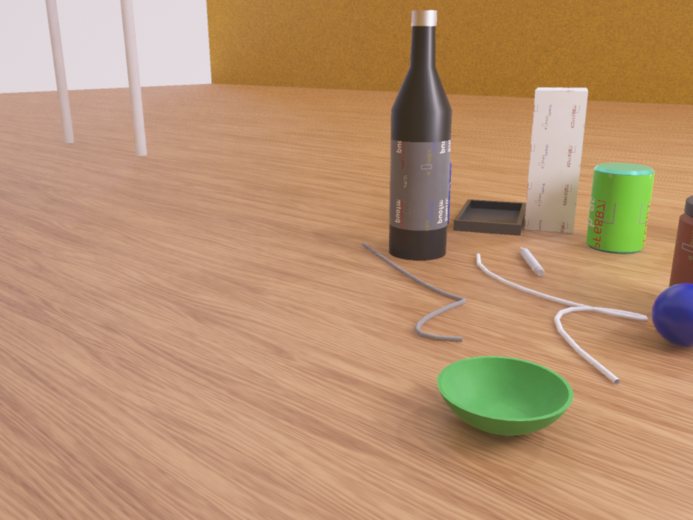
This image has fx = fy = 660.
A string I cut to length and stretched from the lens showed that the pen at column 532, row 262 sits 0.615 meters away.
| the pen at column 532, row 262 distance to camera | 0.615 meters |
